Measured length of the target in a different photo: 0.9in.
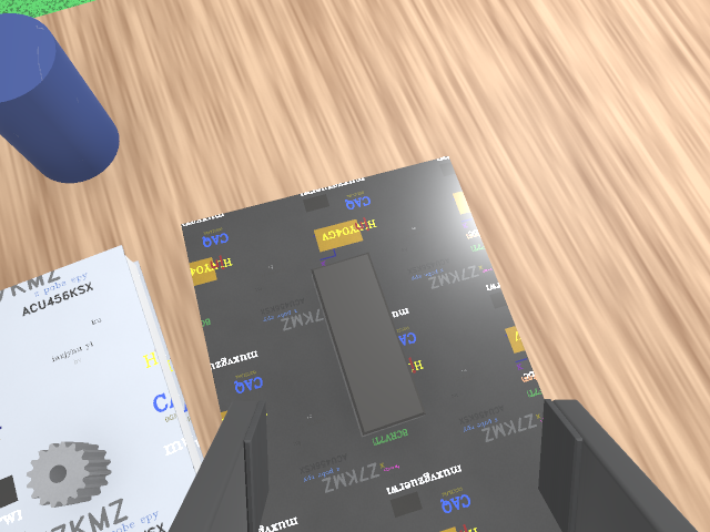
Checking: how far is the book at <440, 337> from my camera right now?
10.2in
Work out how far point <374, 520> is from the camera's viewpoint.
9.2in
